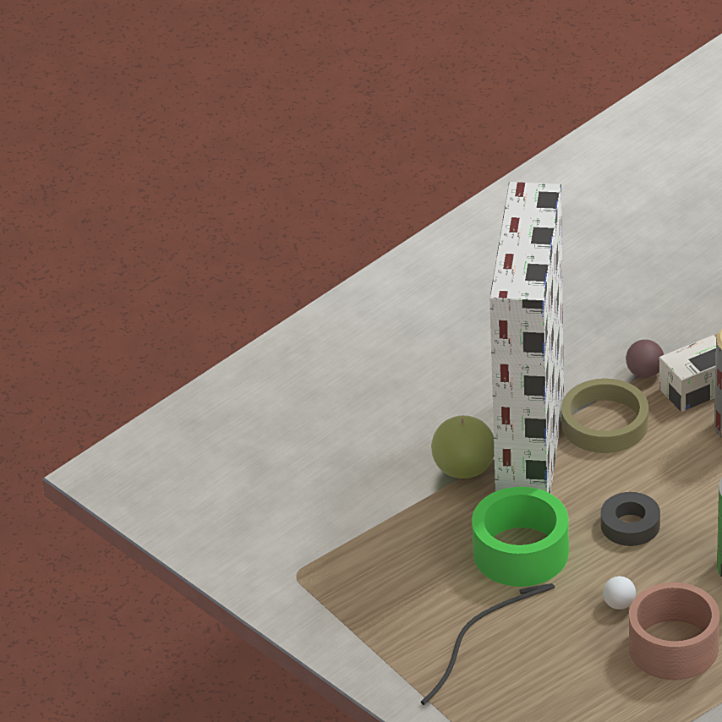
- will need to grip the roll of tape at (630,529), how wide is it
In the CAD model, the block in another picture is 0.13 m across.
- 0.06 m
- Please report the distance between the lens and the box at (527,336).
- 3.66 m
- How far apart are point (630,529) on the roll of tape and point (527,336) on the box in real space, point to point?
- 0.26 m
